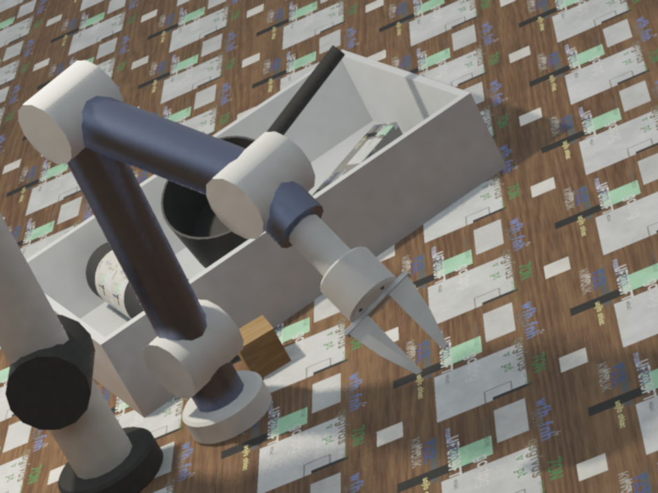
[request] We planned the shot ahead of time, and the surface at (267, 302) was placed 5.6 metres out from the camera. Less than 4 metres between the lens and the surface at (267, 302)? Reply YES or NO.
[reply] NO
